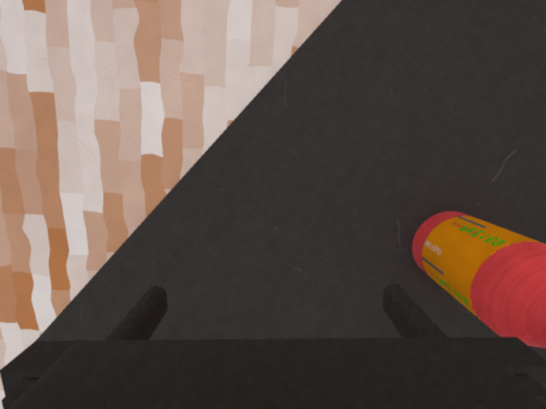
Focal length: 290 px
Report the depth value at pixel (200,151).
about 209 millimeters
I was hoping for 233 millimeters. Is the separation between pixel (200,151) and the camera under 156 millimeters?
no
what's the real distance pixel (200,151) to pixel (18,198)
about 139 millimeters
